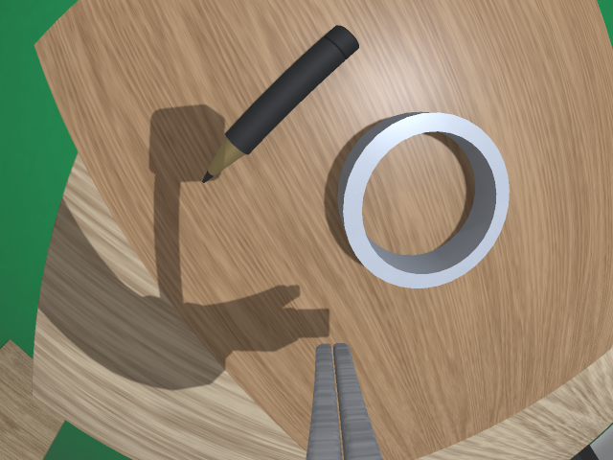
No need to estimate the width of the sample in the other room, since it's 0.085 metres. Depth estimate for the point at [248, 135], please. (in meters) 0.143
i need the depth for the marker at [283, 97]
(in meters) 0.136
